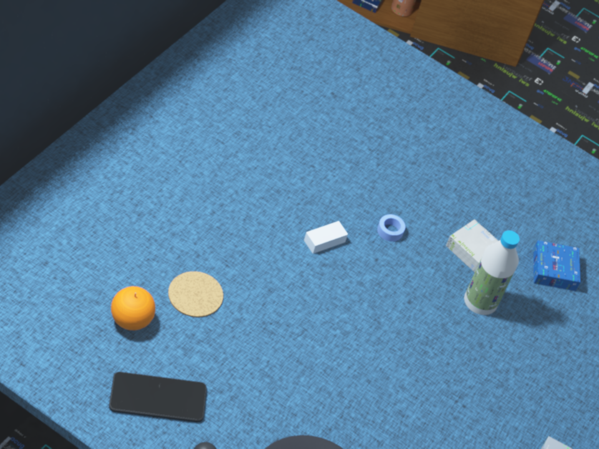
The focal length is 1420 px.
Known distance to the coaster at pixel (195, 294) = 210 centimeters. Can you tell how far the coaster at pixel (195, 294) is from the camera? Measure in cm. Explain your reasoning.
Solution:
Distance from the camera ≈ 210.0 cm (your figure)
So the depth is 210.0 cm.
